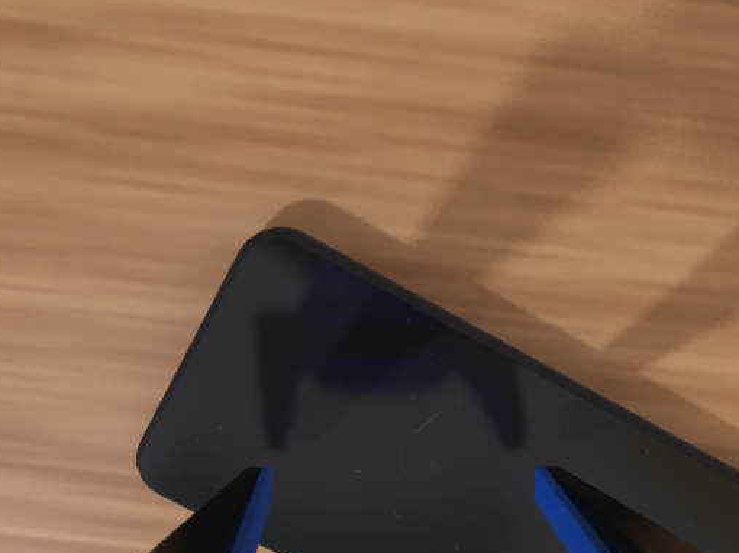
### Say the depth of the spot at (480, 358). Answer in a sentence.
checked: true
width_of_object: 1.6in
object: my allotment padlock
It's roughly 3.9in from the lens.

